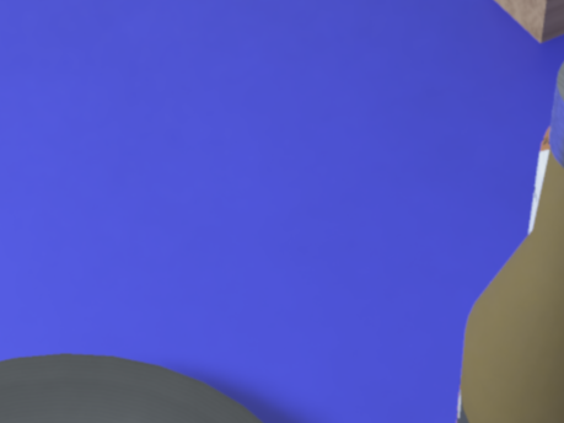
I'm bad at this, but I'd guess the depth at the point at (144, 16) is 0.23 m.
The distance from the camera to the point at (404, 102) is 0.6 m.
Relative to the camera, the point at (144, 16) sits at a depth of 0.66 m.
